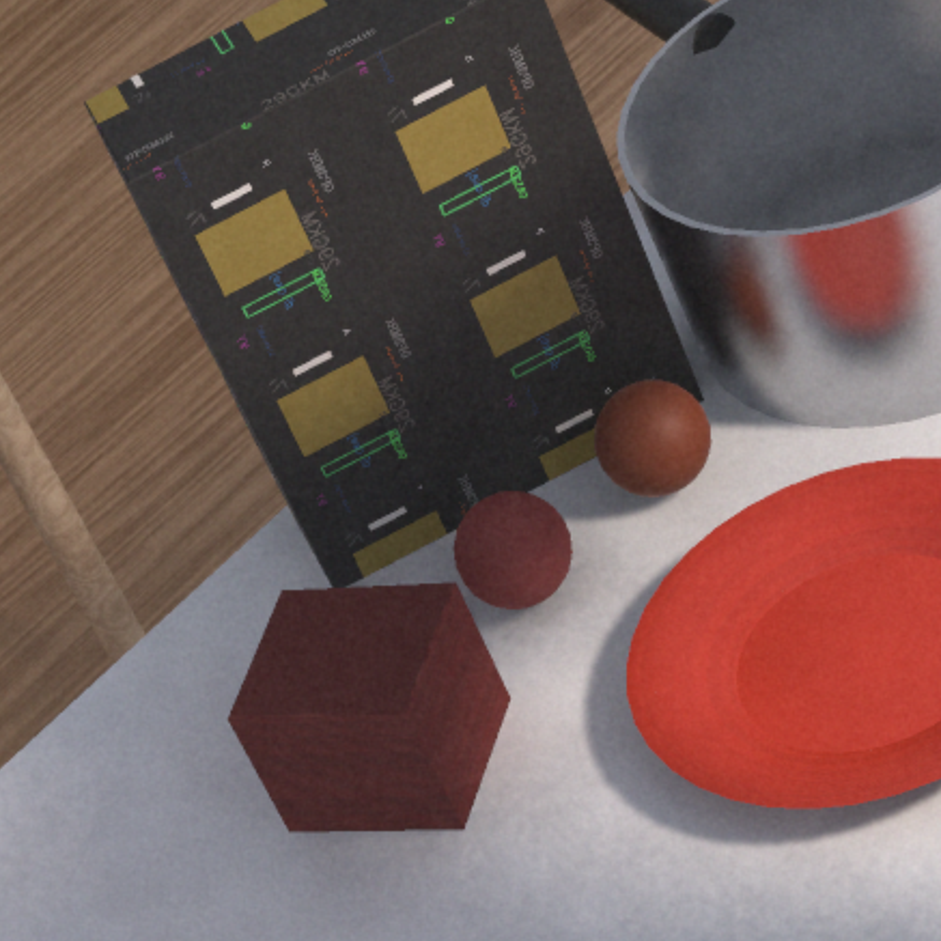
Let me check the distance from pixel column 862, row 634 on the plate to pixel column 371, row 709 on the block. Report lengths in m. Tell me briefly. approx 0.17m
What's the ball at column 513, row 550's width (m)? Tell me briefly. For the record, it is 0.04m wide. According to the information above, 0.04m.
